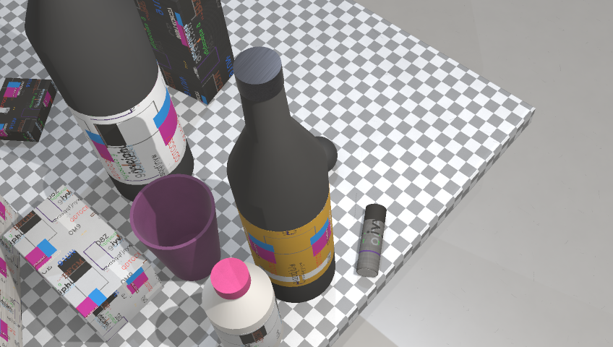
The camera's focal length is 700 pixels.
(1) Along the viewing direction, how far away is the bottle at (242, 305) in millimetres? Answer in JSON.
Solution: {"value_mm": 555}
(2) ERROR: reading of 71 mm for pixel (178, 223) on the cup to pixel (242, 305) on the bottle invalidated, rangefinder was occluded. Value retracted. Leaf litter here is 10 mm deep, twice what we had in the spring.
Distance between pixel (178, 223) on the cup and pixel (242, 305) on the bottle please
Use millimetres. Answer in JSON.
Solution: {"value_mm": 164}
